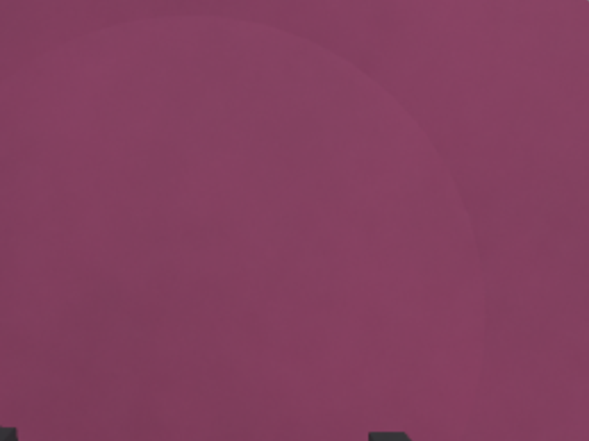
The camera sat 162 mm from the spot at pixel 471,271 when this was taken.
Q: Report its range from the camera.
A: 162 mm.
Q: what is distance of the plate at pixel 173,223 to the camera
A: 148 mm.
